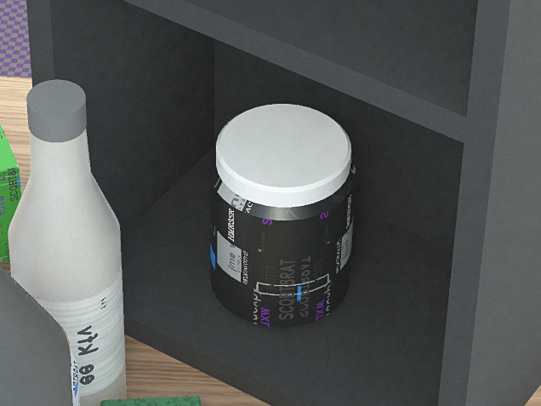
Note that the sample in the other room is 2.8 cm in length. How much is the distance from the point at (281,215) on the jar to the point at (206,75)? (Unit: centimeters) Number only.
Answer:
16.9
